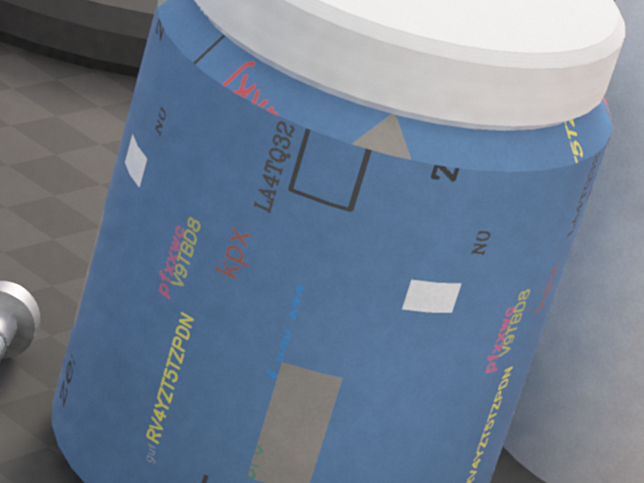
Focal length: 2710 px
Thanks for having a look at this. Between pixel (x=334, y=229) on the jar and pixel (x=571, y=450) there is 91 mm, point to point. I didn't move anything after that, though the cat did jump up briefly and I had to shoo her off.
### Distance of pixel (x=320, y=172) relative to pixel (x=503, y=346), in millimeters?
Approximately 41 mm.

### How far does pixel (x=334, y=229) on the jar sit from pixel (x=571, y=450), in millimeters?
91 mm.

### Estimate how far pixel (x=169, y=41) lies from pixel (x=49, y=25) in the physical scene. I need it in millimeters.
Approximately 164 mm.

